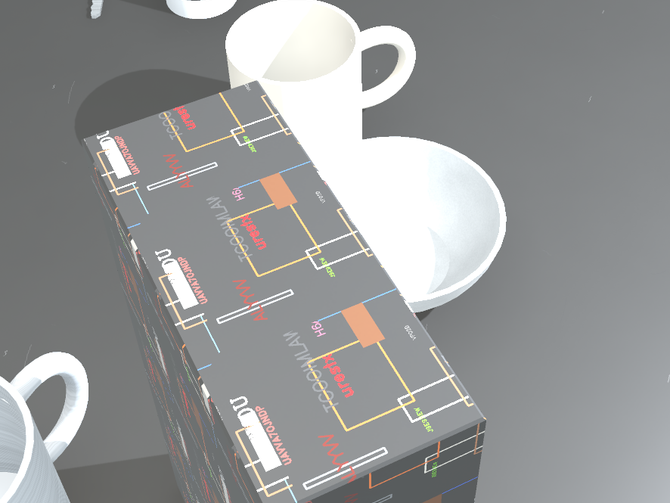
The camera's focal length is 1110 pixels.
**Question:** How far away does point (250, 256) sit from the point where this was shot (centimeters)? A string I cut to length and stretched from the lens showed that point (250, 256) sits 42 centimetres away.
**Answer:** It's 42 cm away.

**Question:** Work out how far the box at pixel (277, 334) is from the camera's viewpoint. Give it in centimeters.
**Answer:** 39.6 cm from the camera.

